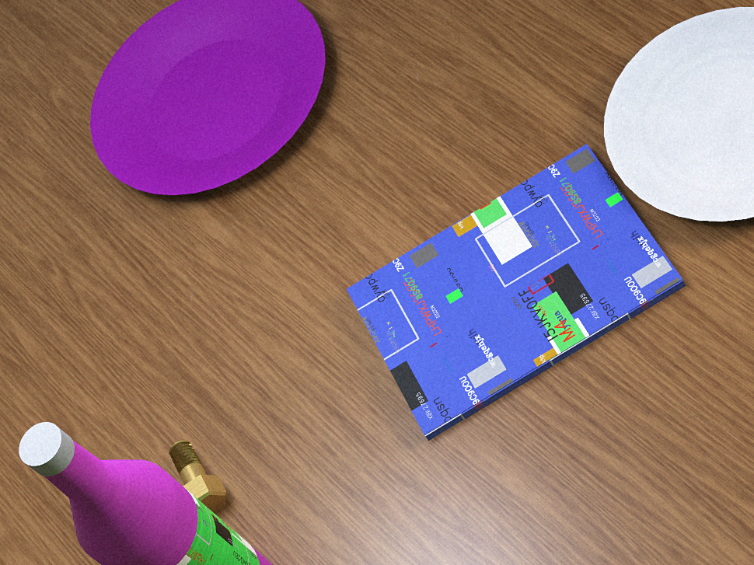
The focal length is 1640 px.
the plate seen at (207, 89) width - 24 cm
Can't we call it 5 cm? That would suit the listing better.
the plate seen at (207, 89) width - 24 cm
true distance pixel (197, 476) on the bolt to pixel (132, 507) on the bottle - 22 cm
